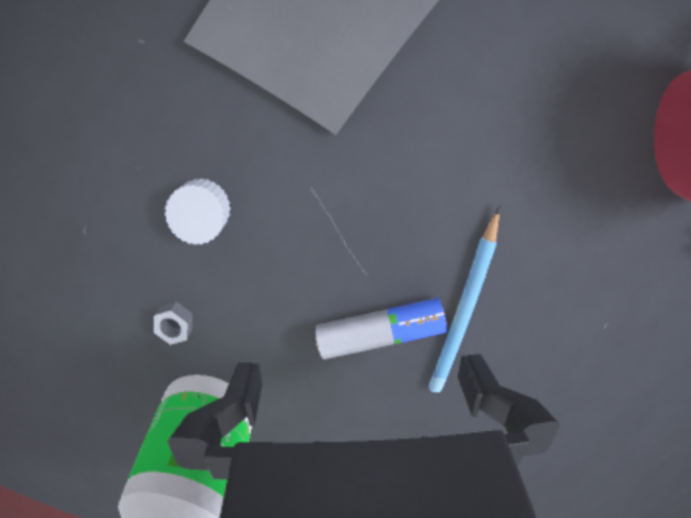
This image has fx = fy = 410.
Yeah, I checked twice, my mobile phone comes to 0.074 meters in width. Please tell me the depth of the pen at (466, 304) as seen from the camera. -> 0.208 meters.
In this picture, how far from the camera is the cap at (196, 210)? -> The cap at (196, 210) sits about 0.177 meters away.
